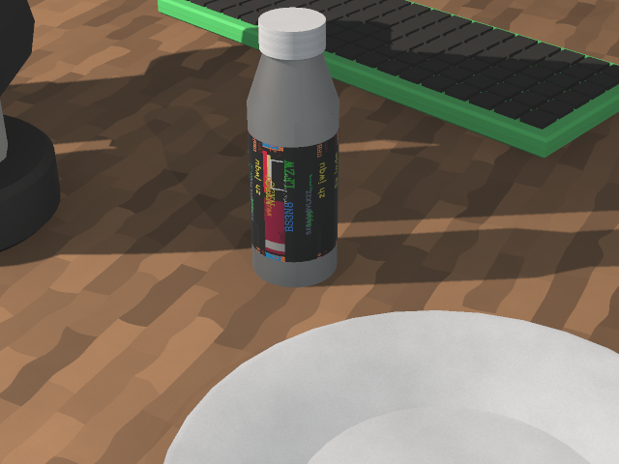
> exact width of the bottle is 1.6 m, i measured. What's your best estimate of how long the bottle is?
5.3 in
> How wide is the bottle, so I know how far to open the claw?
About 1.6 in, going by the photo. Is 1.6 m a typo?
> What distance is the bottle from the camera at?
18.9 in
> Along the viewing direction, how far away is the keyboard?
27.9 in
